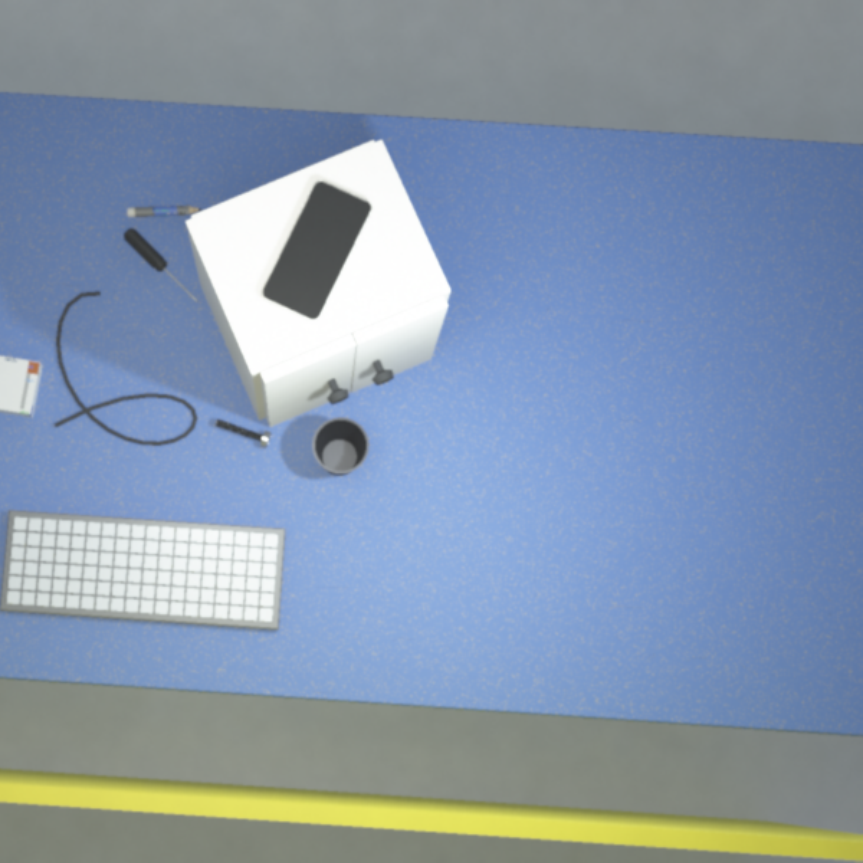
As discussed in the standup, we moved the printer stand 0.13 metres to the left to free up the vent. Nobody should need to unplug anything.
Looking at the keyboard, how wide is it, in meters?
0.13

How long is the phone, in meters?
0.16

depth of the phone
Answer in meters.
2.17

